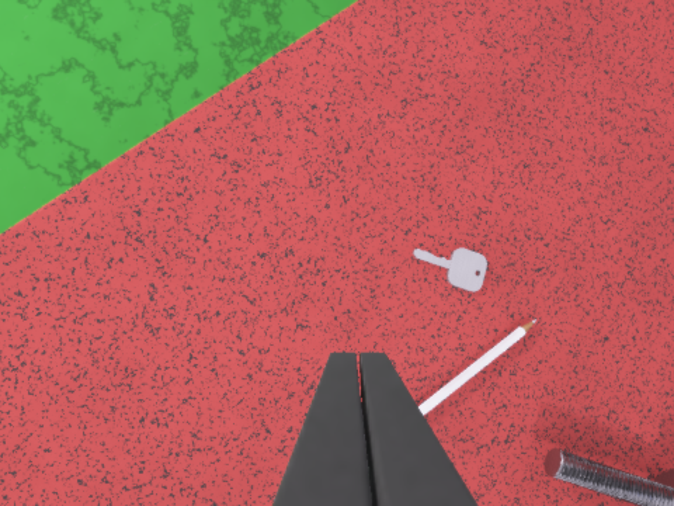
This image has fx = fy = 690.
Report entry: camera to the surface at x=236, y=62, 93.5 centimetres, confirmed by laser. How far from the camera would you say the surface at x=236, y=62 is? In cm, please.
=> It's 93.5 cm away.
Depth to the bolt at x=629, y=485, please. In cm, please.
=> The depth is 42 cm.
